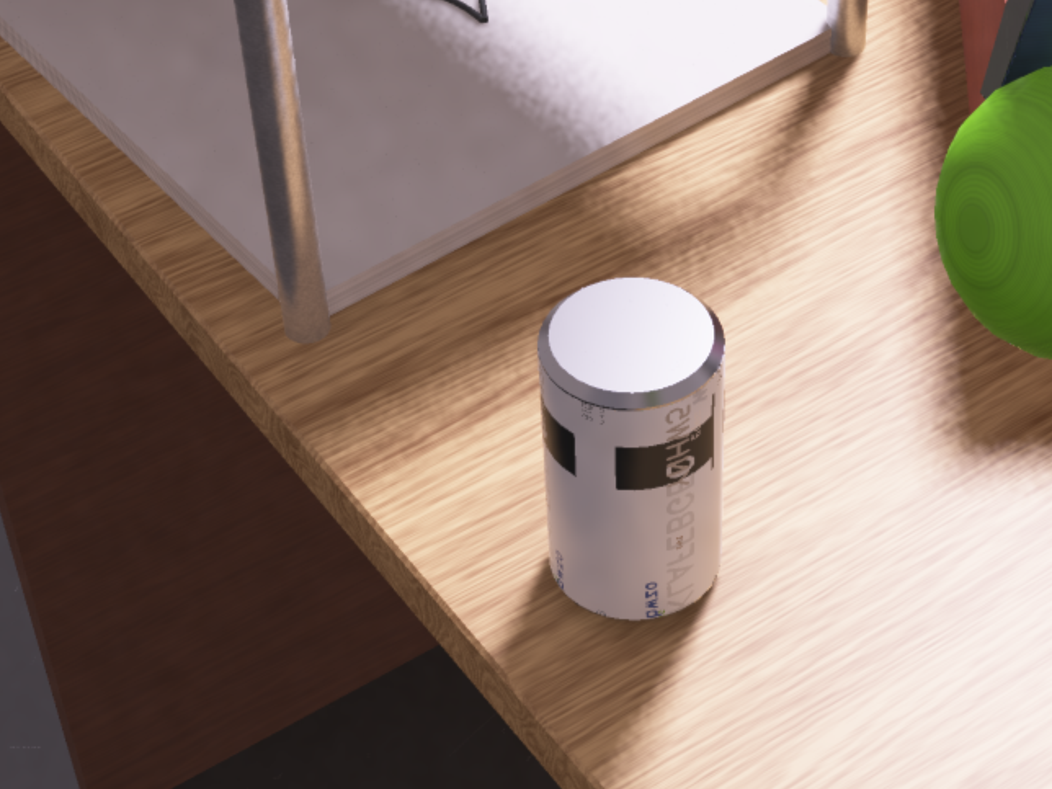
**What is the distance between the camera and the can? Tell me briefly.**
Somewhere near 880 millimetres.

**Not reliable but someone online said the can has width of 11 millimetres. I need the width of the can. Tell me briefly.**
roughly 64 millimetres

